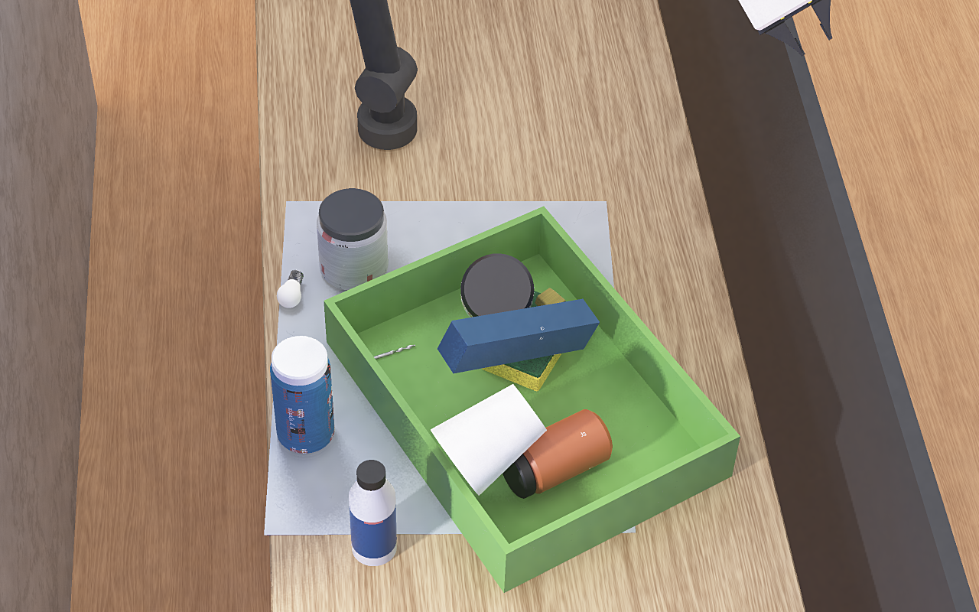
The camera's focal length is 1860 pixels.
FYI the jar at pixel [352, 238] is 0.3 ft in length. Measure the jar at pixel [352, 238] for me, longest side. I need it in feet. 0.3 ft
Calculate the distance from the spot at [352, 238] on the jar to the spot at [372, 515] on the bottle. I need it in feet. ~1 ft
